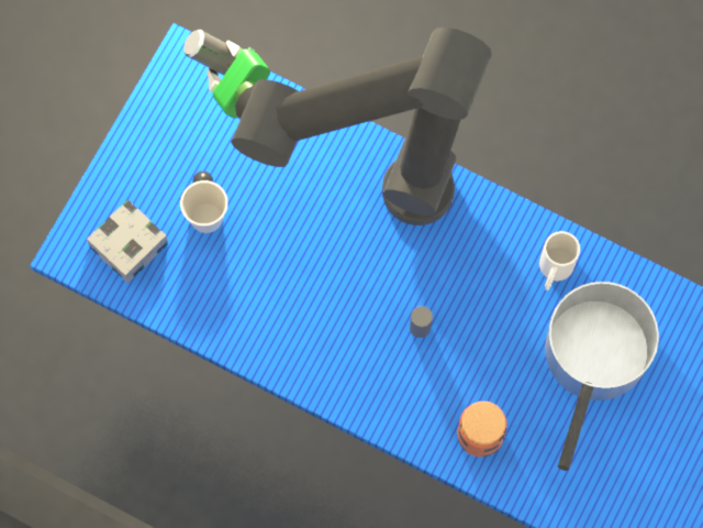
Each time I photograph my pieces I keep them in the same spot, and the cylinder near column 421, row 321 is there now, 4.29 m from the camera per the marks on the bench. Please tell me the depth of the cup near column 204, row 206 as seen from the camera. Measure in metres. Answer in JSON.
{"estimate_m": 4.43}
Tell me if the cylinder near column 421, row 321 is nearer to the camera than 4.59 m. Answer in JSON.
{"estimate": true}
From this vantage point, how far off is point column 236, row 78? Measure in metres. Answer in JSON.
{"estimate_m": 4.06}
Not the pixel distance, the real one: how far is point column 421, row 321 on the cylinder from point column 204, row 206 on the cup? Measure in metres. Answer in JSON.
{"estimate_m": 0.5}
